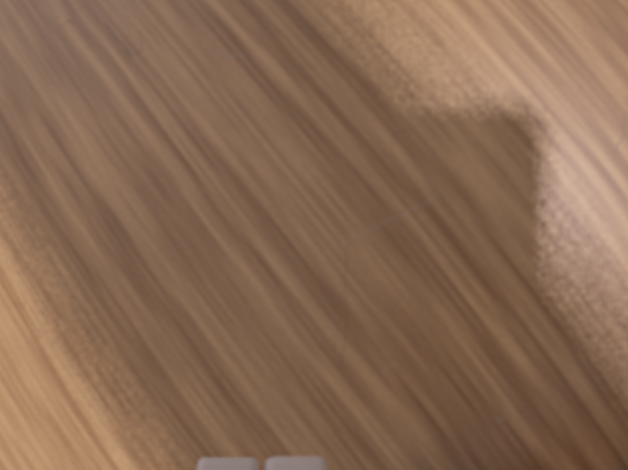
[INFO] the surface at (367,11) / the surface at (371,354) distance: 0.06 m
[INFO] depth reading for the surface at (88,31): 0.13 m
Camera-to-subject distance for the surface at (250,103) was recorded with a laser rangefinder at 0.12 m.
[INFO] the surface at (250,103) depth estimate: 0.12 m
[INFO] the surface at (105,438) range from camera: 0.13 m
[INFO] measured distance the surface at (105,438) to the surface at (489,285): 0.09 m
